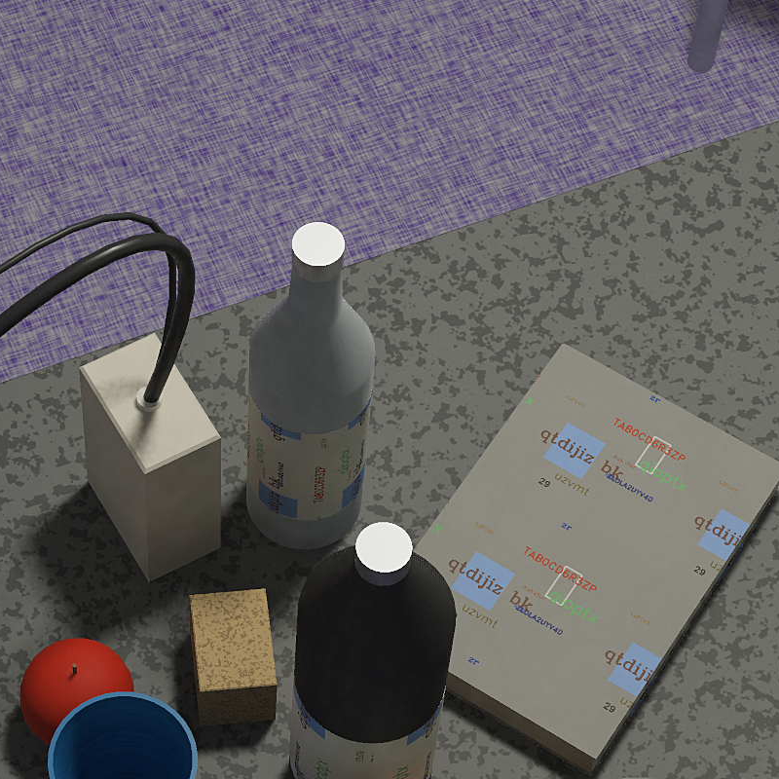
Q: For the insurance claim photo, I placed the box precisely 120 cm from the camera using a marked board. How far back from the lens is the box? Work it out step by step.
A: Distance from the camera = 120.0 cm, as given
Answer: 120.0 cm
